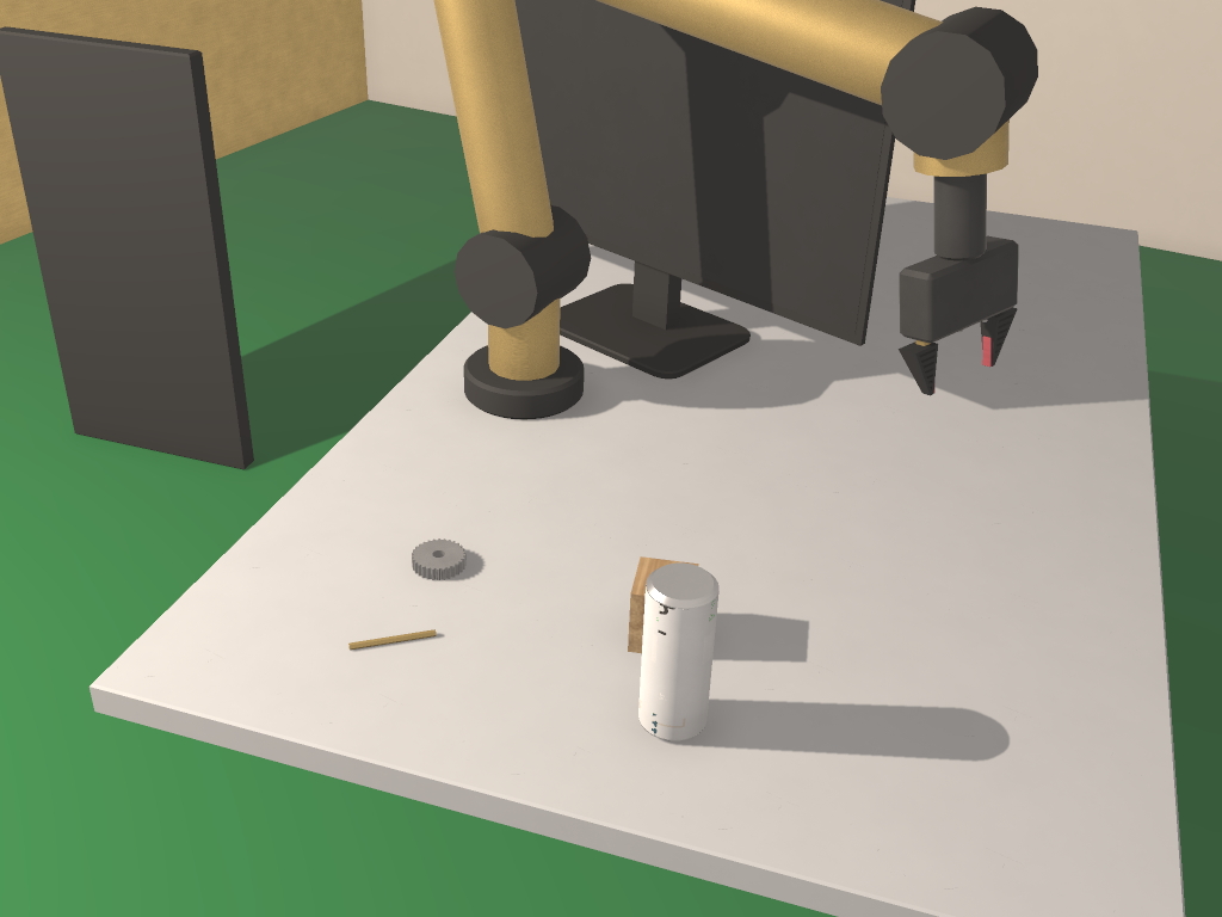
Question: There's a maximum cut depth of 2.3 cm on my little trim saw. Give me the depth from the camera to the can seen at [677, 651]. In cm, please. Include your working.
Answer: True size ~ 5.1 cm
Edge pixels: (642, 649), (712, 654)
Size in pixels = sqrt((712 - 642)**2 + (654 - 649)**2) = 70 px
Focal length ~ 1300 px
Depth = focal length * true size / size in pixels = 1300 * 5.1 / 70 = 94.7 cm
